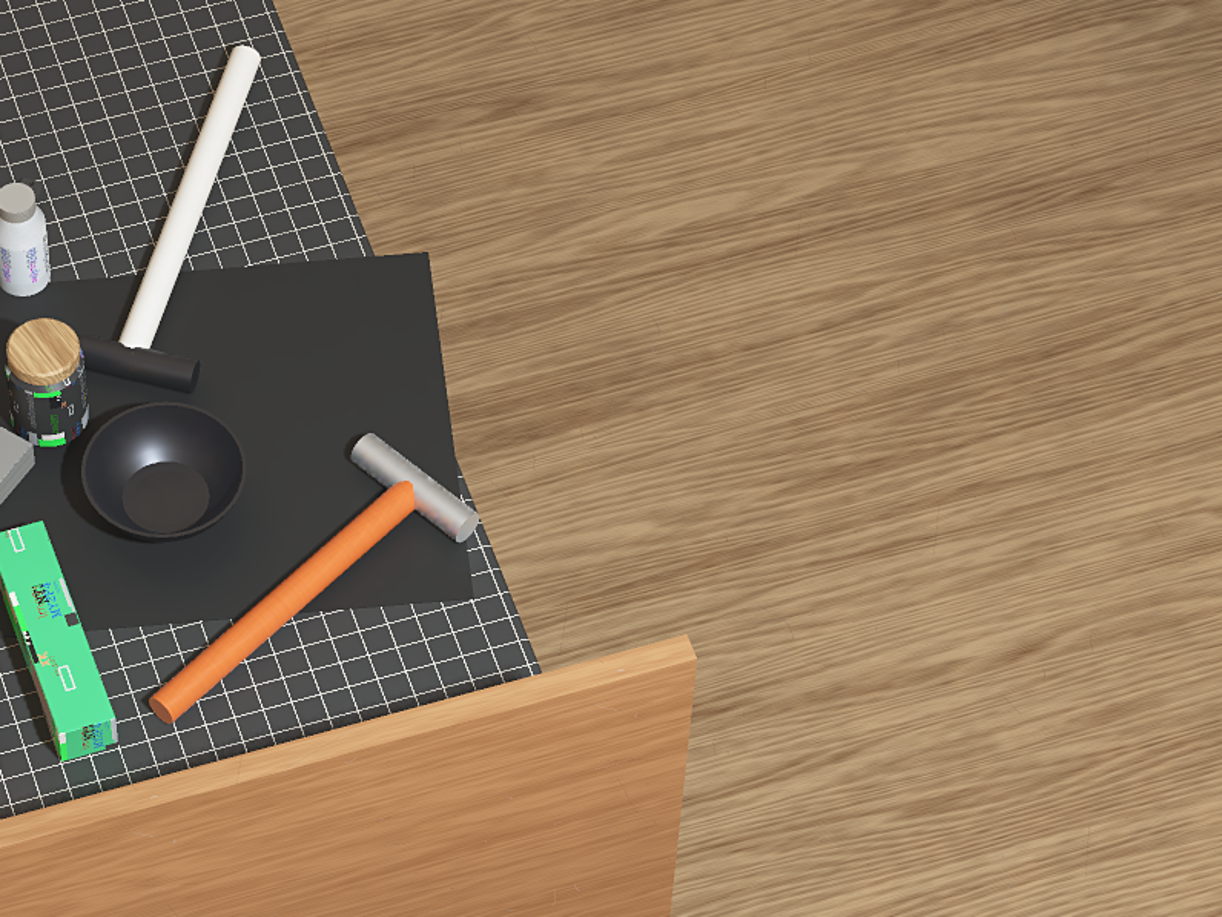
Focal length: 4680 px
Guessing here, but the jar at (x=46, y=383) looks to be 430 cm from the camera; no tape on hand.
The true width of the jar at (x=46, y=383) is 6 cm.
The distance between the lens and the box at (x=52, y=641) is 348 cm.
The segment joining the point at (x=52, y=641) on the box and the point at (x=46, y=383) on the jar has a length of 21 cm.
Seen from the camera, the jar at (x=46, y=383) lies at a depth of 355 cm.
